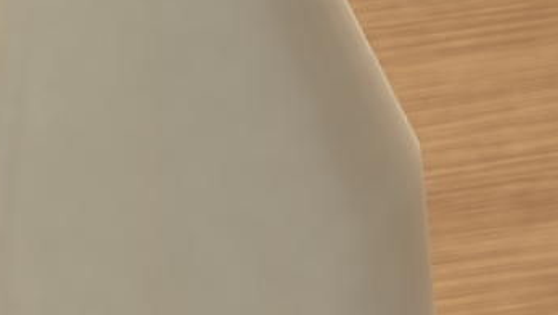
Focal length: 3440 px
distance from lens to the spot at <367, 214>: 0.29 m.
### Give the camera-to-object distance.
0.29 m

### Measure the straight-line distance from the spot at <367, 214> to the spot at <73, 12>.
About 0.03 m

